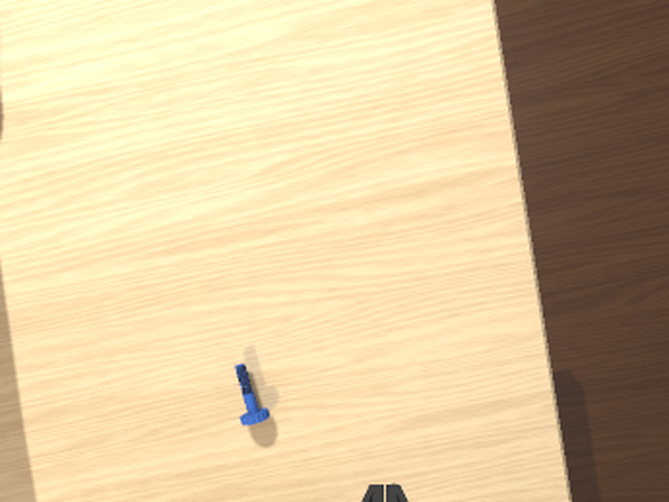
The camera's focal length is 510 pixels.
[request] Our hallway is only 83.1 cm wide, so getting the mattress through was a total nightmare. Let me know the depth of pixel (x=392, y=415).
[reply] 25.1 cm
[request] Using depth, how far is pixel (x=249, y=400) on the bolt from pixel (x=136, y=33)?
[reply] 18.2 cm
